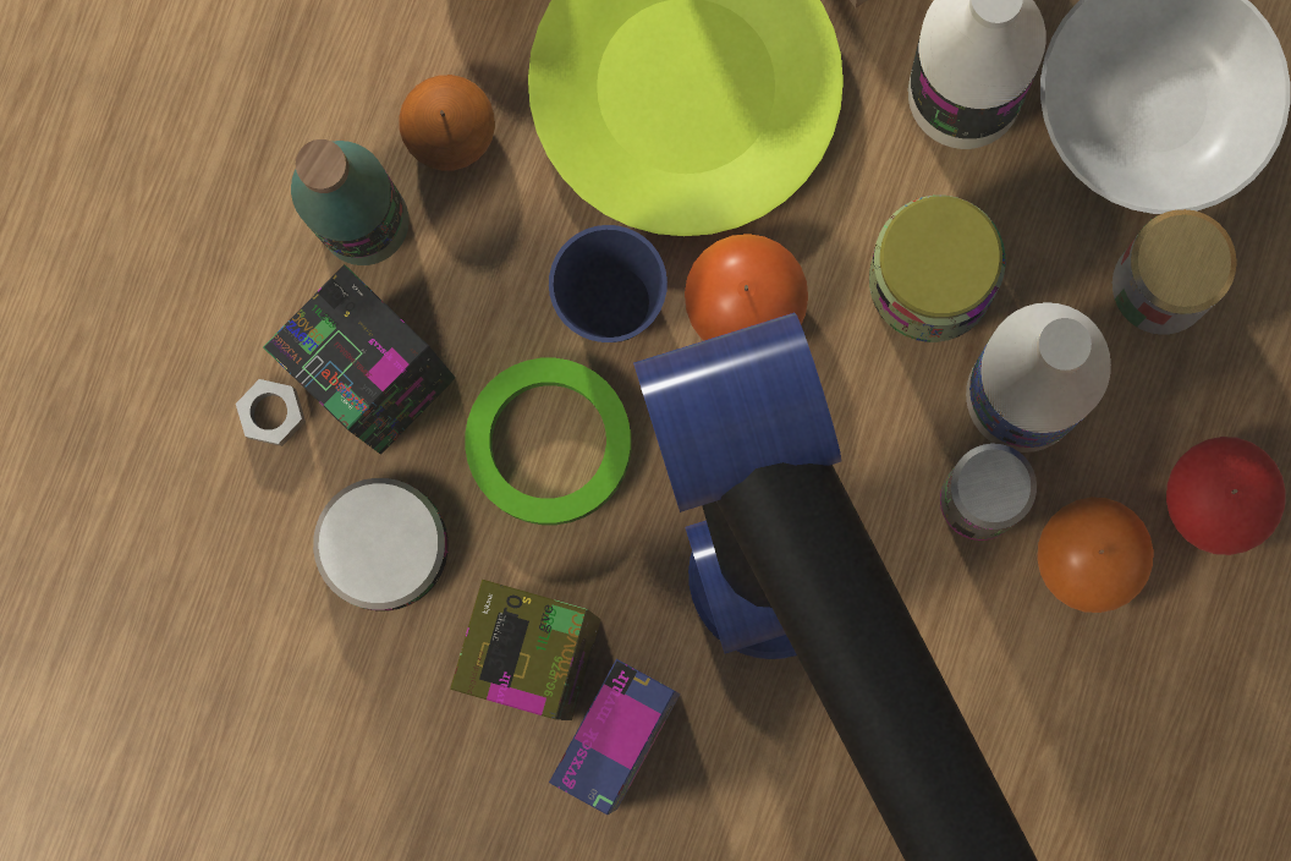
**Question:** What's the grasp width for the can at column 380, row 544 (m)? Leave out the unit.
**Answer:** 0.09

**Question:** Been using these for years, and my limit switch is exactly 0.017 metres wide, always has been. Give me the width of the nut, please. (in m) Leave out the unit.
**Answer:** 0.05

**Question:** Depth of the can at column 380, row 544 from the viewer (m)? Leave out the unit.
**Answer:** 2.23

